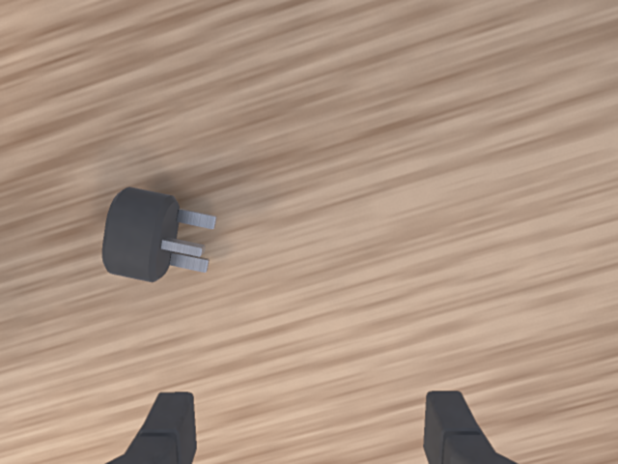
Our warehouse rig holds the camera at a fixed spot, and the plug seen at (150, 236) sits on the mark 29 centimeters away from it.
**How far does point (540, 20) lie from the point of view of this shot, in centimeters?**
30.4 cm

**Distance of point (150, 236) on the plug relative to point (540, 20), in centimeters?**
25.3 cm

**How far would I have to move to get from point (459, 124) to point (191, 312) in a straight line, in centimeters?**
20.3 cm

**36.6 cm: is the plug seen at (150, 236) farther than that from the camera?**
no

